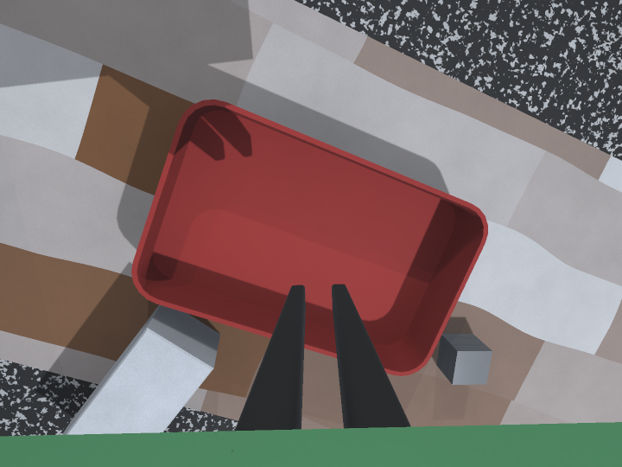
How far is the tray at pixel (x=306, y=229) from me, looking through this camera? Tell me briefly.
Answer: Depth: 0.226 m.
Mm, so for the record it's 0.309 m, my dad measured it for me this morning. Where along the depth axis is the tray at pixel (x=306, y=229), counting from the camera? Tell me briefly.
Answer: Depth: 0.309 m.
